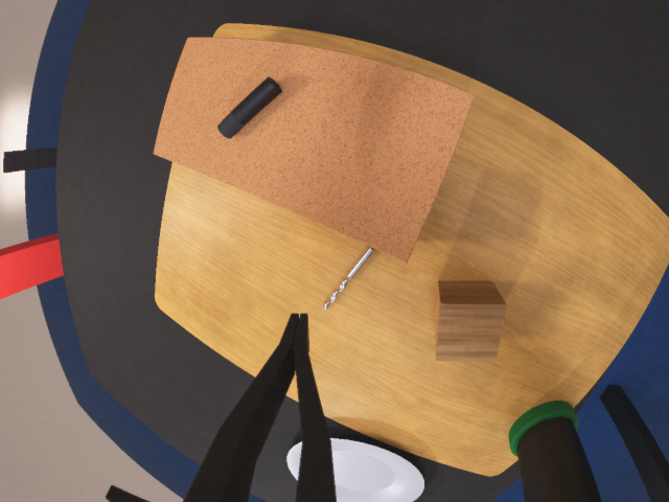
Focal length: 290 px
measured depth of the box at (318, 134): 17 centimetres.
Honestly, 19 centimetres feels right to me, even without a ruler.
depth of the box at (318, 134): 17 centimetres.
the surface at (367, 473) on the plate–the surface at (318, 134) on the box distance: 42.5 centimetres.
